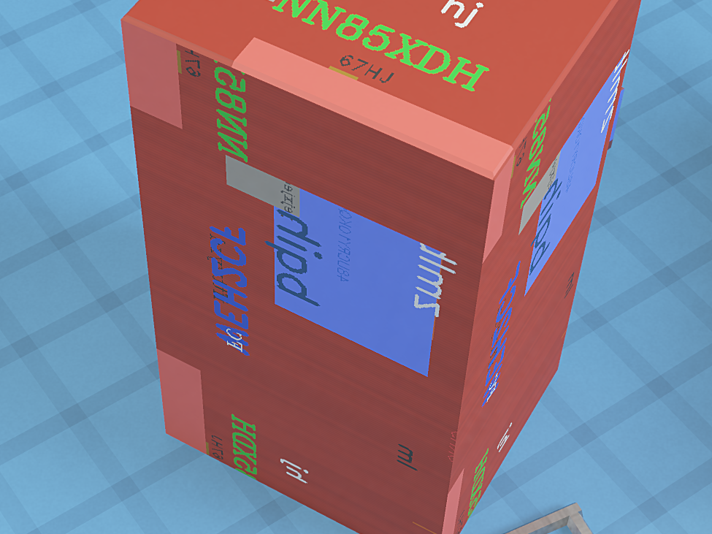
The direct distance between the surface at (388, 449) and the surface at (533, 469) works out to 5.7 cm.
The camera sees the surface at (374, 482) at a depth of 34.6 cm.
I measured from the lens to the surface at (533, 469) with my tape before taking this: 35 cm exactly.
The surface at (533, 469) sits 35 cm from the camera.
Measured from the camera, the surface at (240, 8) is 25.8 cm away.
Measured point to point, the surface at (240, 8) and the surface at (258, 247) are 4.4 cm apart.
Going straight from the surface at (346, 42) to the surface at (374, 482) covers 10.1 cm.
